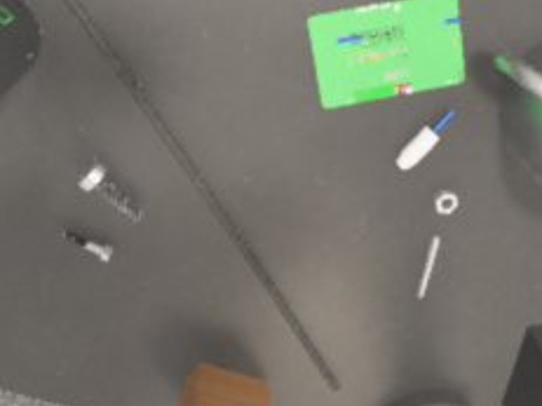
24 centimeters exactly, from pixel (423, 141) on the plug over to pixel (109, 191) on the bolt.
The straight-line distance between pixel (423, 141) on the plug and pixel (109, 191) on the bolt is 24 centimeters.
